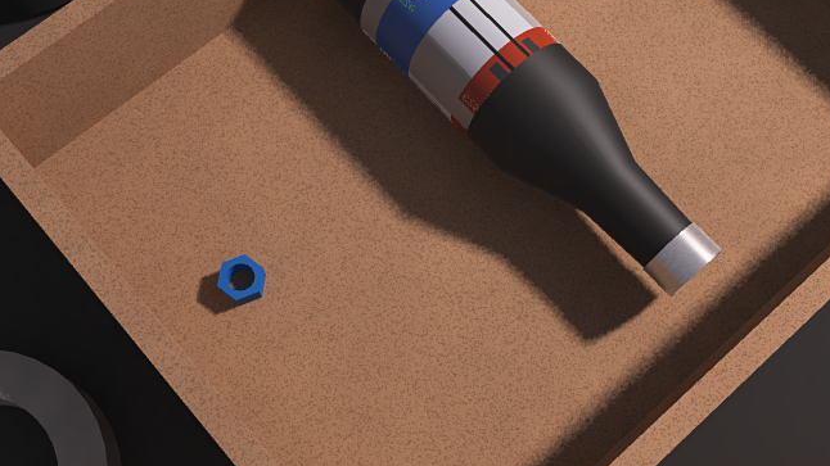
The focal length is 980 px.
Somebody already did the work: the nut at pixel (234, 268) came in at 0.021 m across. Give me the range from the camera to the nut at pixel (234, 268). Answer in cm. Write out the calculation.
Physical size = 2.1 cm (as stated)
Opposite edges: (219, 288), (264, 271)
Size in pixels = √((264 − 219)² + (288 − 271)²) = 48 px
Distance from the camera = focal length × physical size / size in pixels = 980 × 2.1 / 48 = 42.9 cm
